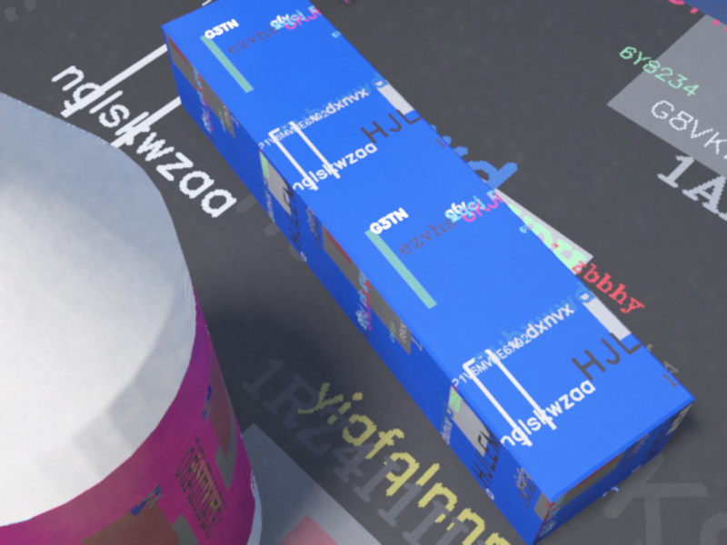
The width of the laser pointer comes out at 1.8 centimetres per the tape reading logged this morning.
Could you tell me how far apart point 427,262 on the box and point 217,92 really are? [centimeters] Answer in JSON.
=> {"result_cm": 8.5}
